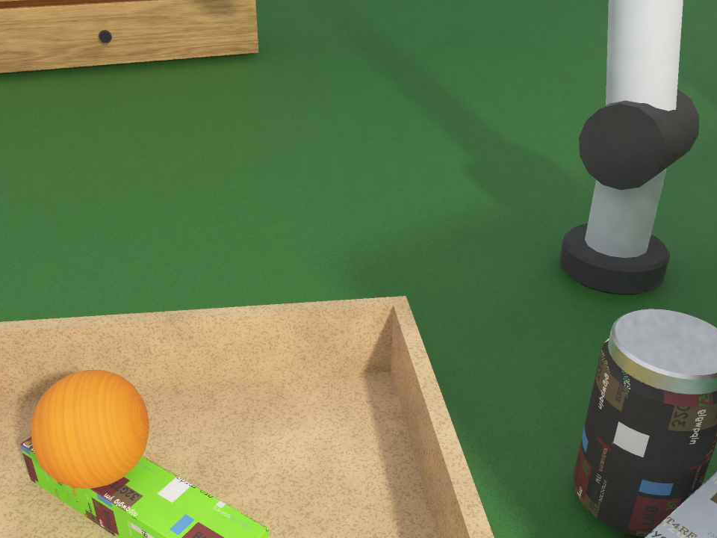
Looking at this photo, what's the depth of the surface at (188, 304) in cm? about 75.2 centimeters
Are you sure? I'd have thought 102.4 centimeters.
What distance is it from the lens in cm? about 75.2 centimeters
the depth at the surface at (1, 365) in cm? about 59.4 centimeters
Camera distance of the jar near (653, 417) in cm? about 44.6 centimeters
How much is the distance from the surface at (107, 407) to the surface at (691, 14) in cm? about 225.4 centimeters
